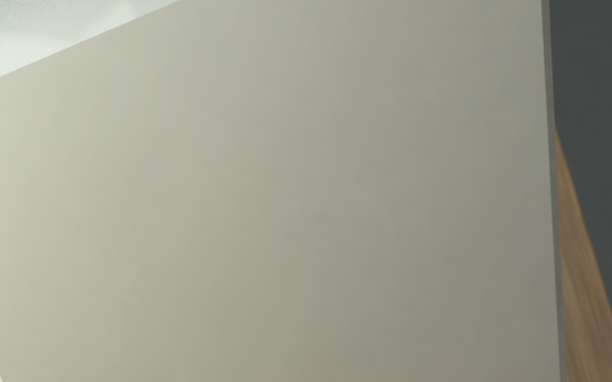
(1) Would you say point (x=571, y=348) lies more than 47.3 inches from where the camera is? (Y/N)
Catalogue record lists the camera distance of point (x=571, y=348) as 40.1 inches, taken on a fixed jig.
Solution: N
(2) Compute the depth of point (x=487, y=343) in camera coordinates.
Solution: about 32.6 inches
